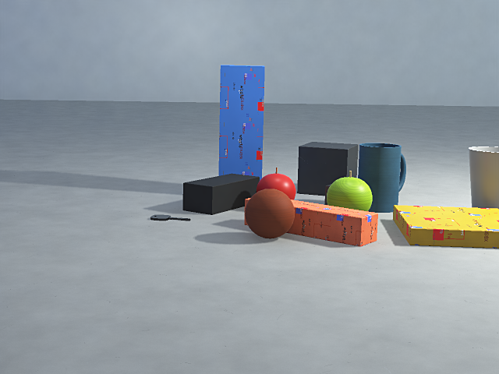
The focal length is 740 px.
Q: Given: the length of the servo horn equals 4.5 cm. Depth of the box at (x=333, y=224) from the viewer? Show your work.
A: Real span ≈ 11.3 cm
Edges: (294, 218), (377, 231)
Apparent span = √((377 − 294)² + (231 − 218)²) = 84 px
Distance from the camera = focal length × real span ÷ apparent span = 740 × 11.3 ÷ 84 = 99.5 cm
